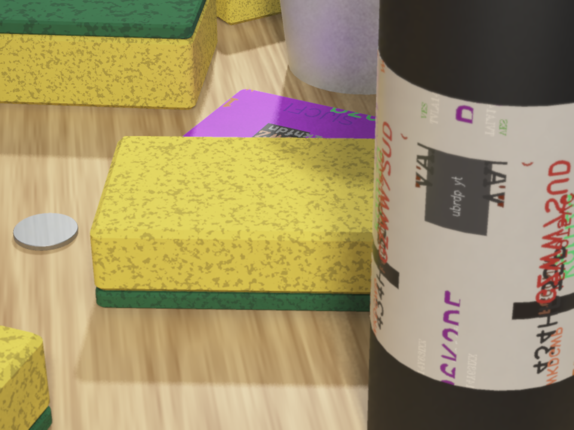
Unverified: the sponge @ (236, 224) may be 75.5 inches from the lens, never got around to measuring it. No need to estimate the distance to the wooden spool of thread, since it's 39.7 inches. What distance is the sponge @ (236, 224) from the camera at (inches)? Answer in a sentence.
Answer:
Its depth is about 16.4 inches.
